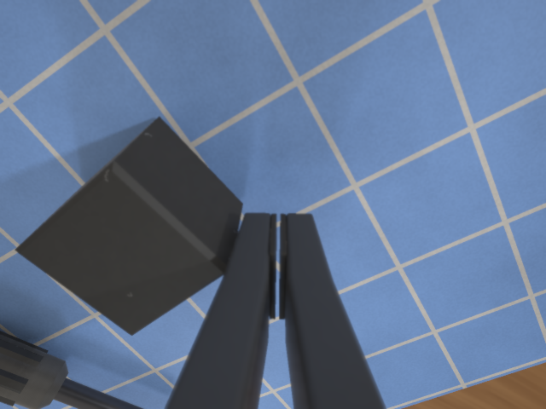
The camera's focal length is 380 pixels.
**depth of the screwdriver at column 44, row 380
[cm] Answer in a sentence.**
The distance from the camera to the screwdriver at column 44, row 380 is 12.5 cm.

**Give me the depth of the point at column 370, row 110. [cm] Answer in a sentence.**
The distance between the lens and the point at column 370, row 110 is 9.4 cm.

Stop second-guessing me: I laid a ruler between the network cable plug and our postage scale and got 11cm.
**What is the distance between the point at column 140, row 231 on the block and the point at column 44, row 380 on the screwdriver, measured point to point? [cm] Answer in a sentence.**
The 3D distance between the point at column 140, row 231 on the block and the point at column 44, row 380 on the screwdriver comes to 8.9 cm.

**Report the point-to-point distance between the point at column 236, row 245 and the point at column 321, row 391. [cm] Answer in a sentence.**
A straight line from the point at column 236, row 245 to the point at column 321, row 391 would be 3.6 cm long.

